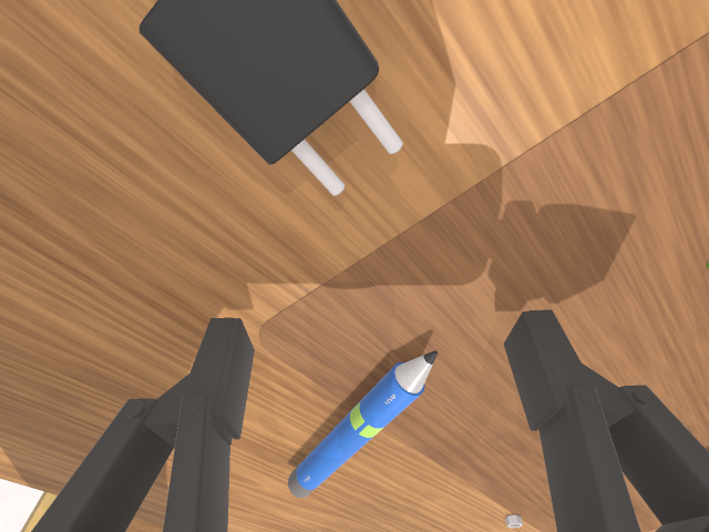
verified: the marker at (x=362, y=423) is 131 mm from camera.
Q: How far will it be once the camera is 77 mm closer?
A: 54 mm
